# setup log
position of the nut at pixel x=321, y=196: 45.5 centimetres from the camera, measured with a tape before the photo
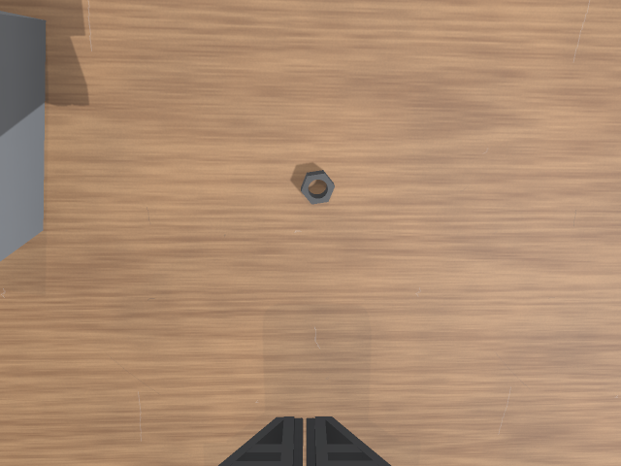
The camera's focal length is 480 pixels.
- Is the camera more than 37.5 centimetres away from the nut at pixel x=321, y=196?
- Yes
